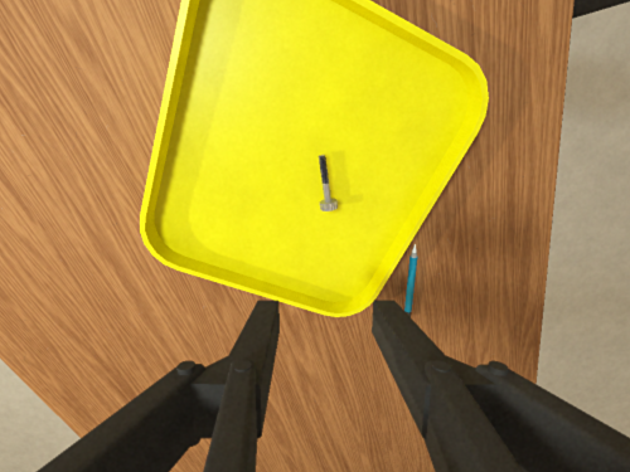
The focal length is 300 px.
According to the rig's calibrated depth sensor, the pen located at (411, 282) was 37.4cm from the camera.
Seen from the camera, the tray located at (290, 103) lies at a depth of 28.6cm.
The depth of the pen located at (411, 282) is 37.4cm.
